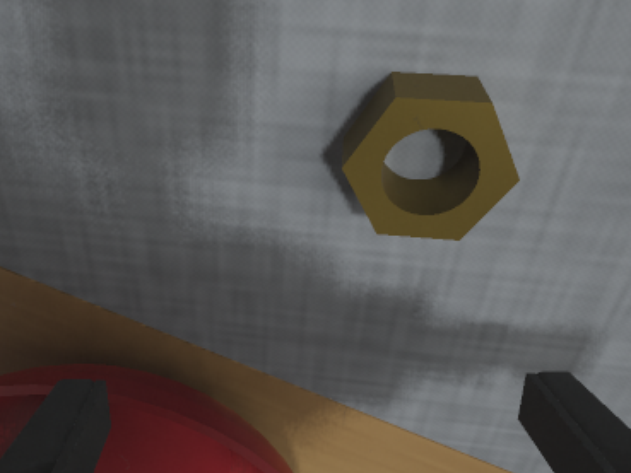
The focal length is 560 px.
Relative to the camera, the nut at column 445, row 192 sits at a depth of 0.104 m.
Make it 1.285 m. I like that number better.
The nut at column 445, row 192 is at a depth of 0.104 m.
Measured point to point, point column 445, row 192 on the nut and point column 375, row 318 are 0.04 m apart.
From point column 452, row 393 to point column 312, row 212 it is 0.064 m.
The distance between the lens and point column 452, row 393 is 0.143 m.
